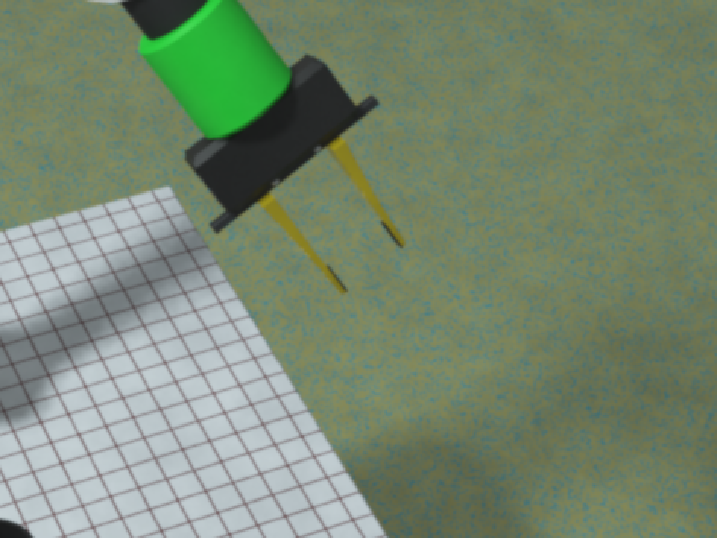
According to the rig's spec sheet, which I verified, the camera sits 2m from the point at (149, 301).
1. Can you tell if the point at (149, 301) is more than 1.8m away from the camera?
yes
